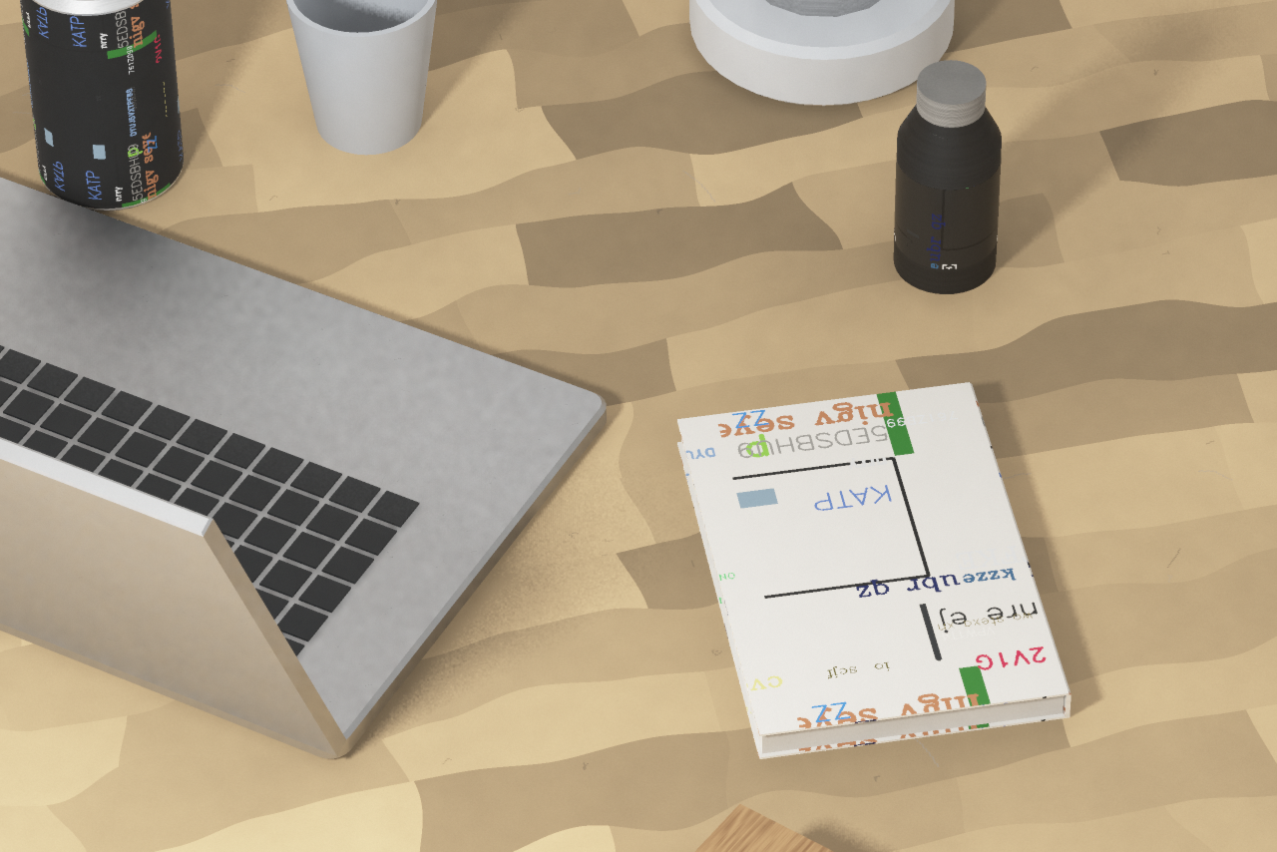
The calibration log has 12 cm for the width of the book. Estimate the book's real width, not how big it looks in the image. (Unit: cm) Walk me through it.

Real span ≈ 12.0 cm (from the question)
There's nothing to calculate: the width is 12.0 cm.
